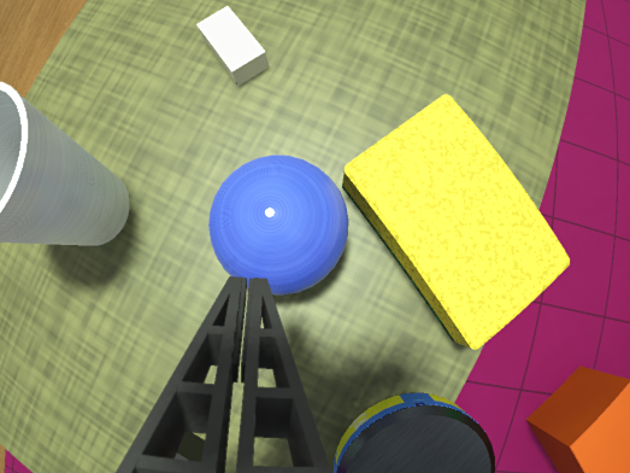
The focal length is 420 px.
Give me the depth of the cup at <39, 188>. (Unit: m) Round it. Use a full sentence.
Seen from the camera, the cup at <39, 188> lies at a depth of 0.14m.
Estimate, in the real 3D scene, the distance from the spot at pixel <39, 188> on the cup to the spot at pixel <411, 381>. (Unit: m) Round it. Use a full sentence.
Taking depth into account, the spot at pixel <39, 188> on the cup and the spot at pixel <411, 381> are 0.21m apart.
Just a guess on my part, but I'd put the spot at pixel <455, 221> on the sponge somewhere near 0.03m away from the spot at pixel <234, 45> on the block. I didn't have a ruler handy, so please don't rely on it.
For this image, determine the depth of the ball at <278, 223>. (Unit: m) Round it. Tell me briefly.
The depth at the ball at <278, 223> is 0.17m.
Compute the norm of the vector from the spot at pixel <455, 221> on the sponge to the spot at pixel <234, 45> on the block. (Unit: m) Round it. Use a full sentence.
A straight line from the spot at pixel <455, 221> on the sponge to the spot at pixel <234, 45> on the block would be 0.16m long.
